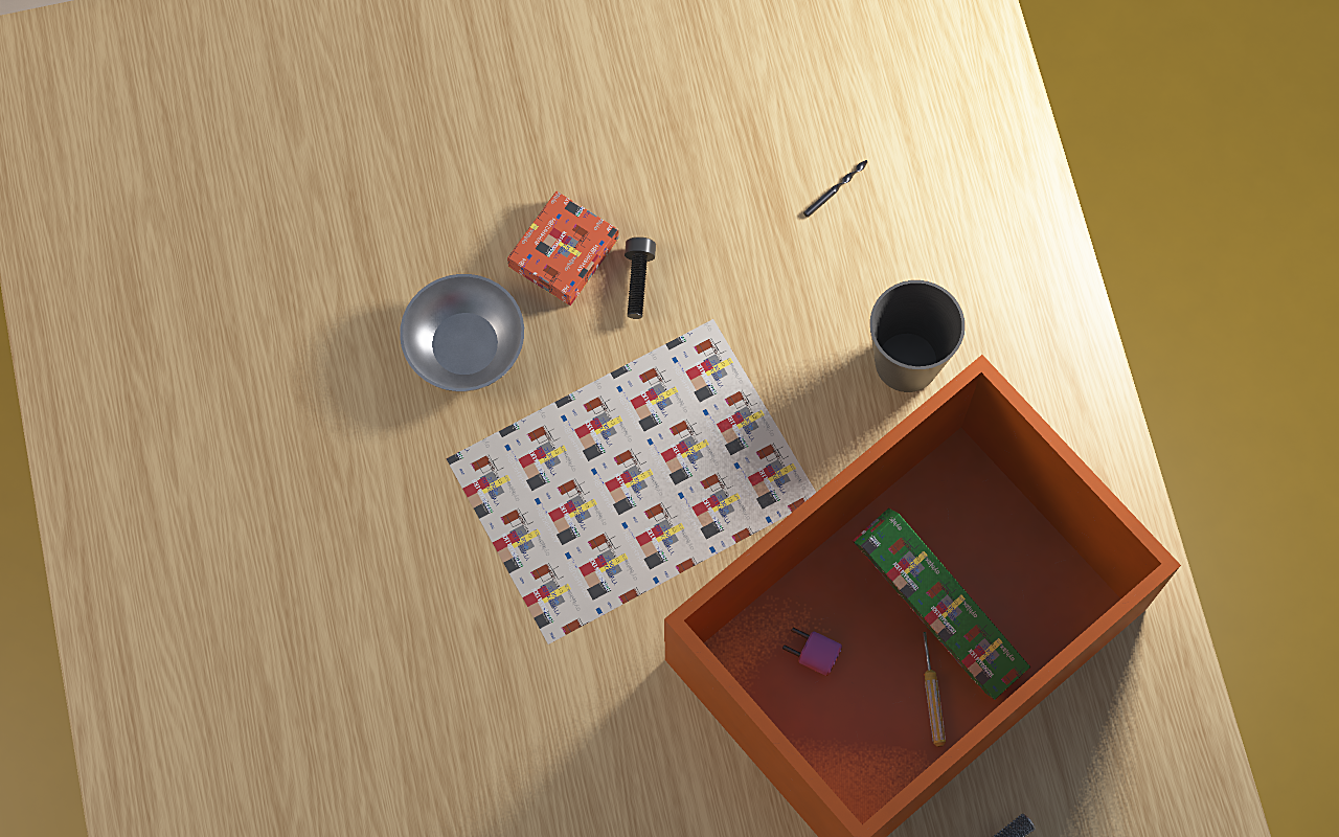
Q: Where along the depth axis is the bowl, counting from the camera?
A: 2.45 metres, roughly.
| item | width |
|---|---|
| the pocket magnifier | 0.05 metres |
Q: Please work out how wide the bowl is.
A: 0.12 metres
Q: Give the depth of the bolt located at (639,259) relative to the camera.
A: 2.45 metres, roughly.
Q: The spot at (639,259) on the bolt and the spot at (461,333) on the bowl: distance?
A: approx 0.19 metres
